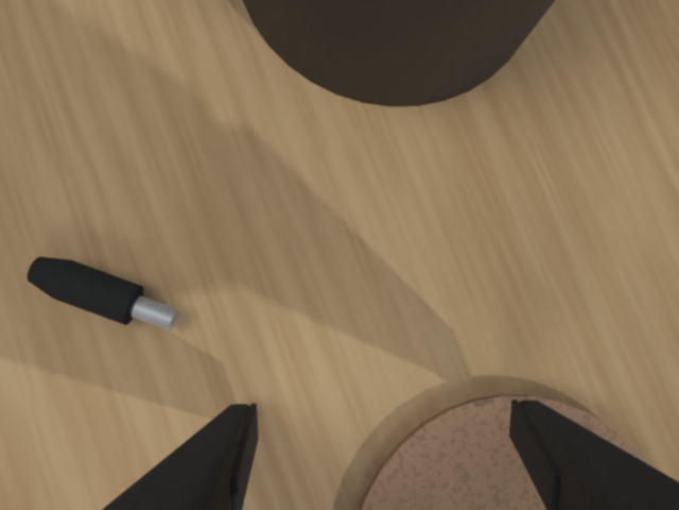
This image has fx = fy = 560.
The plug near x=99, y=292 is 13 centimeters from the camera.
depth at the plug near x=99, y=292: 13 centimeters.
